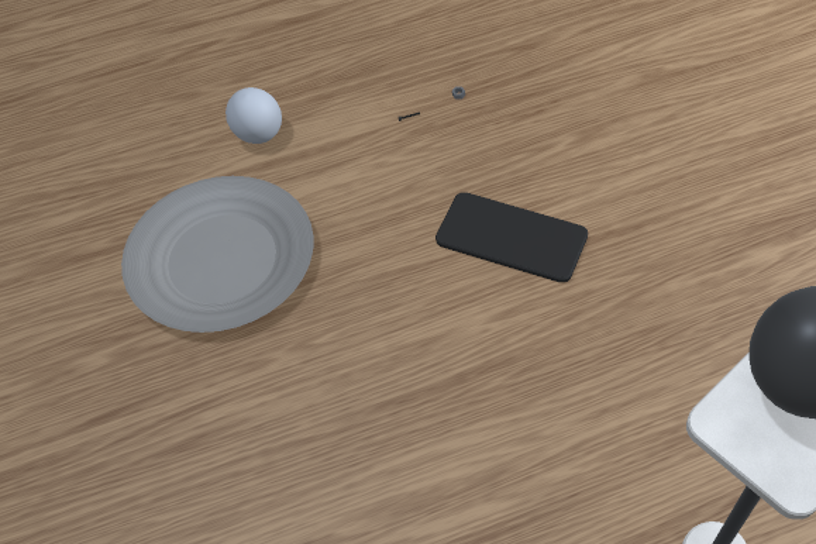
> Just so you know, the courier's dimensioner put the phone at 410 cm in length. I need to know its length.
That 410 cm doesn't fit this picture. I'd estimate 14.2 cm.
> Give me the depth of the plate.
89.4 cm
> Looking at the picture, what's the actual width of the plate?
18.6 cm
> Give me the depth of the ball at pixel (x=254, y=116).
91.8 cm
